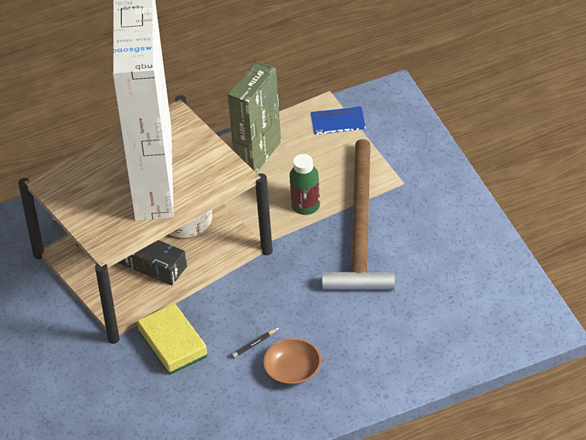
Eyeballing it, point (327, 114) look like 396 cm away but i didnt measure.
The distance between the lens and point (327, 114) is 347 cm.
